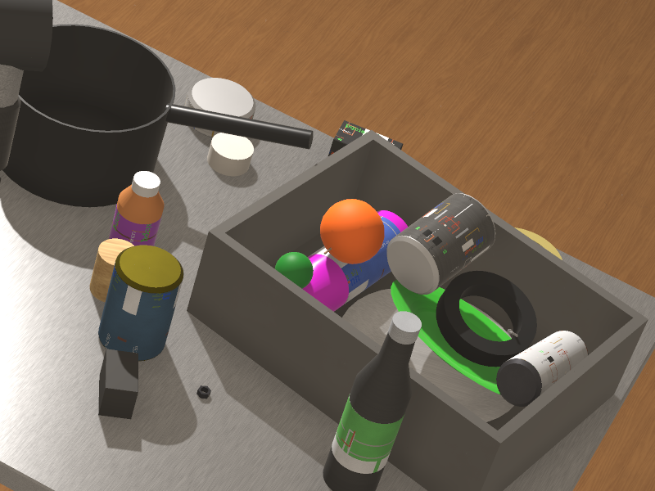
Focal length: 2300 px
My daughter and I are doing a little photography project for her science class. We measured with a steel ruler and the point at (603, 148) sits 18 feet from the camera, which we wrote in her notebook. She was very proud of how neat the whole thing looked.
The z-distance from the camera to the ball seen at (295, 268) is 10.2 feet.
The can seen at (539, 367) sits 9.9 feet from the camera.
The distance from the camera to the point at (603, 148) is 18 feet.
